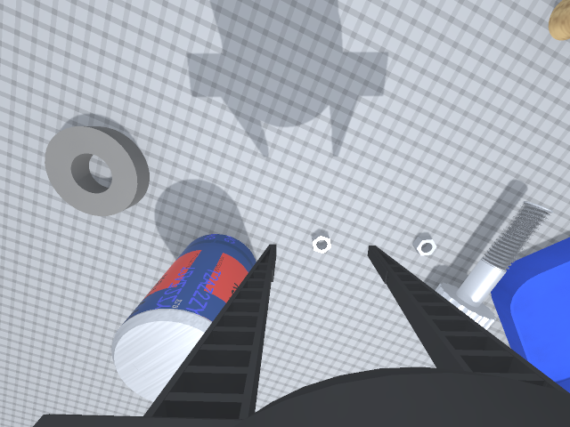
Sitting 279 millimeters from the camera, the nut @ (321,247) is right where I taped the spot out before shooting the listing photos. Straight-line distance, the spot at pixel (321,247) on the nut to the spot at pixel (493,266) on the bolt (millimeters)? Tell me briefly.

Straight line: 173 millimeters.

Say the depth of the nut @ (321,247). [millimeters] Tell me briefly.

I'll go with the given 279 millimeters.

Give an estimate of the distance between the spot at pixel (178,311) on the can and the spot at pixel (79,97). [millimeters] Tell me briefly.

227 millimeters

